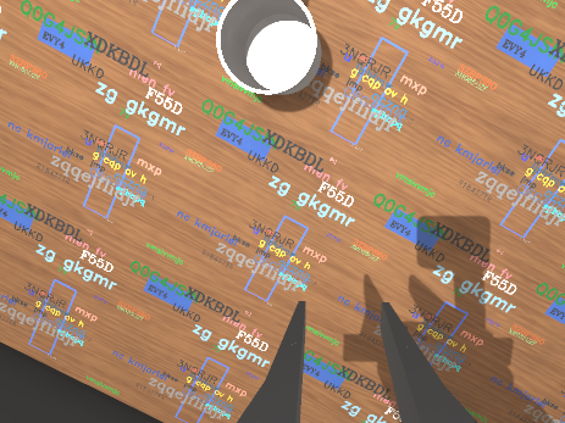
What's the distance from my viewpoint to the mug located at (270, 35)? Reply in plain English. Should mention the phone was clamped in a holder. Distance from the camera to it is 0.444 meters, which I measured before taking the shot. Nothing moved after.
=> I'll go with the given 0.444 meters.
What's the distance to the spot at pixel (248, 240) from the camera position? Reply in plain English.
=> The camera is 0.505 meters from the spot at pixel (248, 240).
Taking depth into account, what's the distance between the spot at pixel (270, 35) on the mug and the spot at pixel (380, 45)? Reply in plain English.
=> It comes to 0.109 meters.
